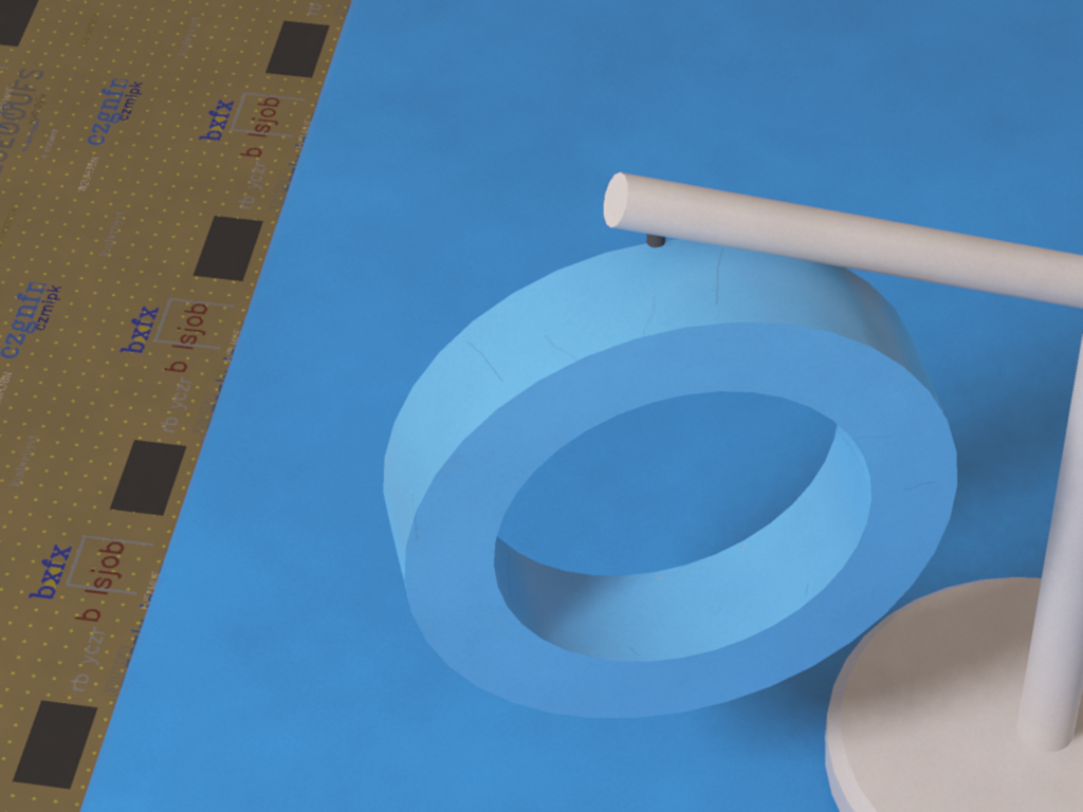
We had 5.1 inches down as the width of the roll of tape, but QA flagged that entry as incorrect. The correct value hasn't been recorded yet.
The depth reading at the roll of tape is 23.2 inches.
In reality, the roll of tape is 4.3 inches wide.
